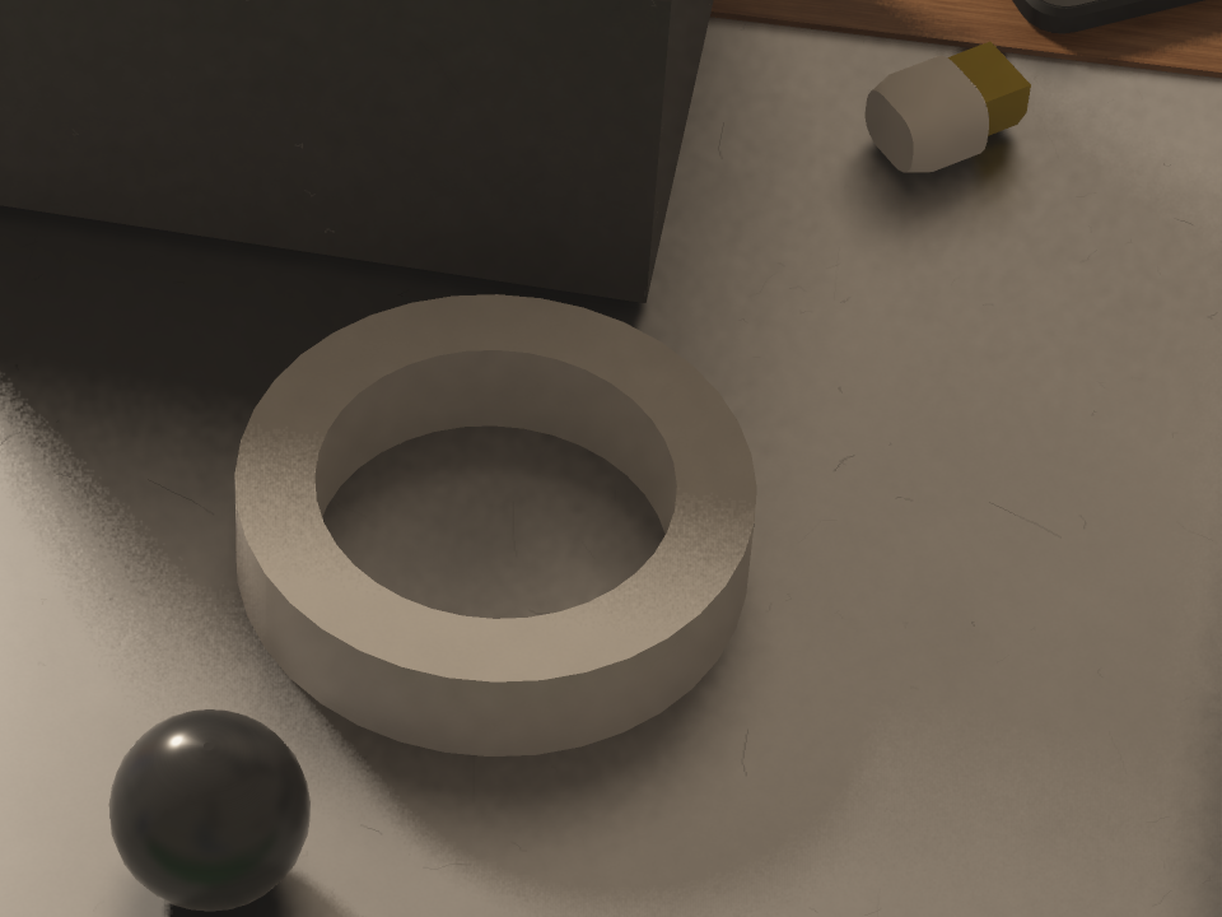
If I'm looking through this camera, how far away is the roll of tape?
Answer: Approx. 93.3 cm.
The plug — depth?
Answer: Approx. 105.4 cm.
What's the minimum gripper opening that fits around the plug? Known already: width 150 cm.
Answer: That 150 cm doesn't fit this picture. I'd estimate 2.5 cm.
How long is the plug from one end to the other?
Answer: Approx. 3.8 cm.
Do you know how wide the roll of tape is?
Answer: Approx. 10.7 cm.
